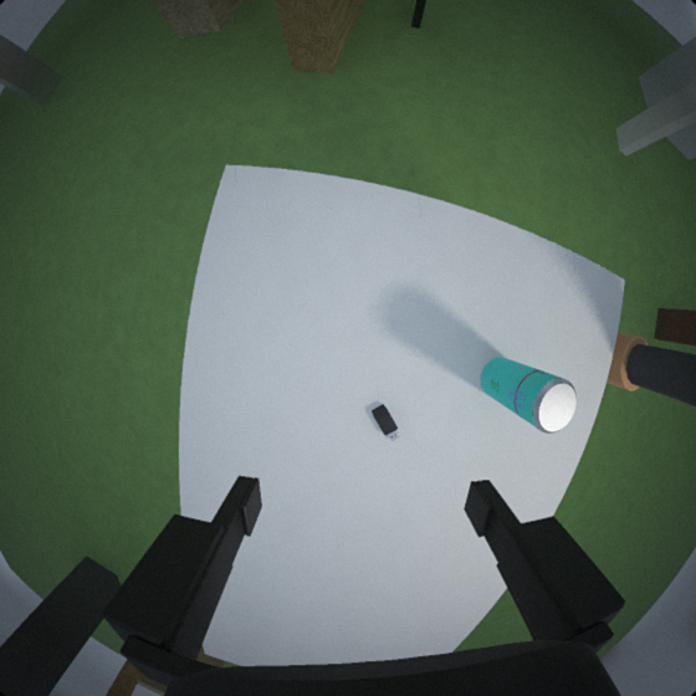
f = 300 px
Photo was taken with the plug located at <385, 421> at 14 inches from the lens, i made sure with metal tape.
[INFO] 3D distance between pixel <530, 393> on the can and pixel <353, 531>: 12.3 inches
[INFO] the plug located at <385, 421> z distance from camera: 14 inches
